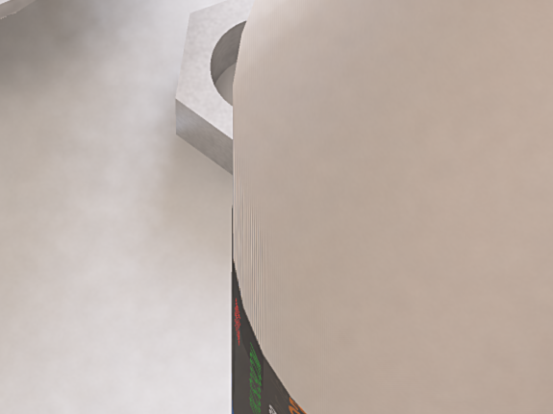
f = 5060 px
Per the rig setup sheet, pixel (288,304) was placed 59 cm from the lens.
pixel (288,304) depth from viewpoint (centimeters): 59
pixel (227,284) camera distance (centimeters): 78.3
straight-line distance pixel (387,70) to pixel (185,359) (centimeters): 22.7
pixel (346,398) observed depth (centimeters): 59.6
